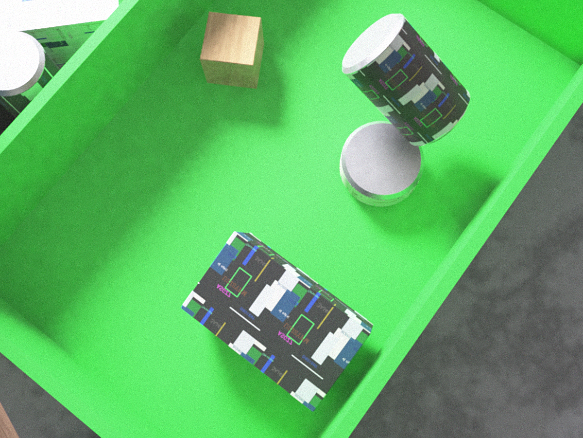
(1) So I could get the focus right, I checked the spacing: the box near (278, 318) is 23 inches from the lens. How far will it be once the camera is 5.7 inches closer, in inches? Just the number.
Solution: 17.3
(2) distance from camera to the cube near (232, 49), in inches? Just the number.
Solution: 26.3
